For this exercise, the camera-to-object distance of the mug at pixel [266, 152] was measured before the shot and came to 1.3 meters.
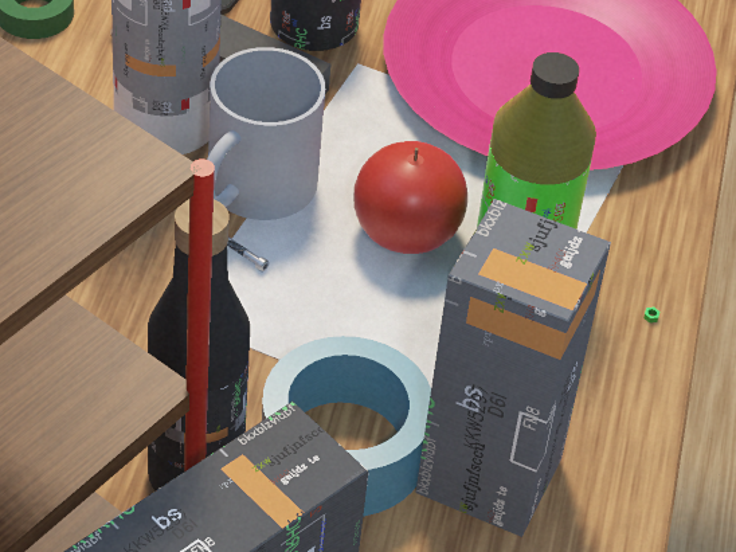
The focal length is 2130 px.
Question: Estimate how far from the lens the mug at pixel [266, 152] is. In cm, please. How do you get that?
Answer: Depth ≈ 130.0 cm (your figure)
There's nothing to calculate: the depth is 130.0 cm.
